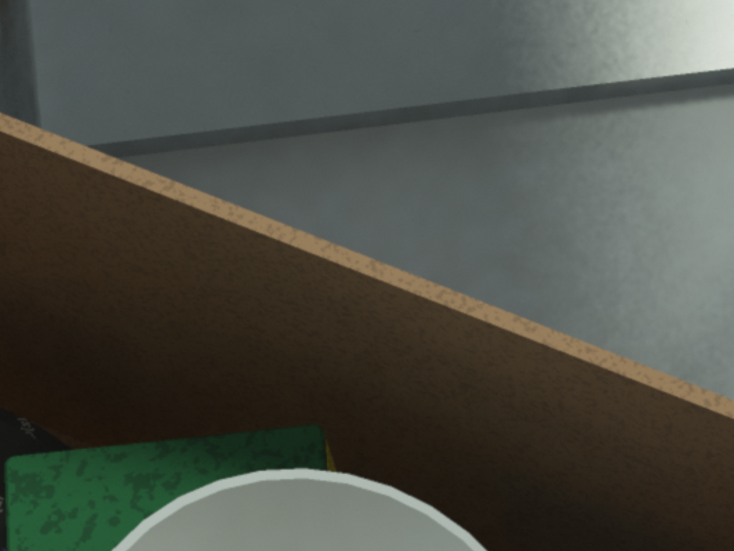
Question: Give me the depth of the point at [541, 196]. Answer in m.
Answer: ~2.5m

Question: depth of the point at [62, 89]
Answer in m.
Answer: ~2.51m

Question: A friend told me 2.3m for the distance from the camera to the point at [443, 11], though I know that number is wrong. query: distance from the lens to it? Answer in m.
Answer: ~2.52m

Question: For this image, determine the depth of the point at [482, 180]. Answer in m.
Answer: ~2.51m

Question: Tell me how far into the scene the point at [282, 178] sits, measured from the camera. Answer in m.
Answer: ~2.51m

